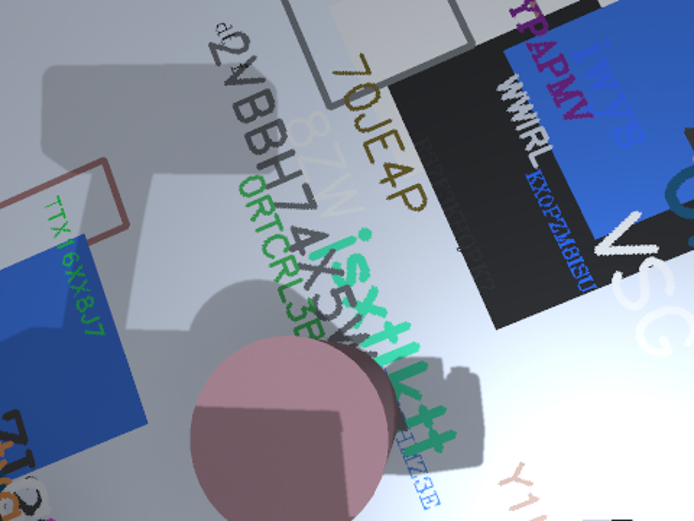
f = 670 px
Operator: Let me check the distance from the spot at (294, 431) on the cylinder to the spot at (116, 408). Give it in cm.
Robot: around 8.9 cm
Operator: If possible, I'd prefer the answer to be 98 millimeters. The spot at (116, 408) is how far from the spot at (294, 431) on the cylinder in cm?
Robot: around 8.9 cm
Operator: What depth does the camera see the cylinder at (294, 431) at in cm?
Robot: around 13.5 cm
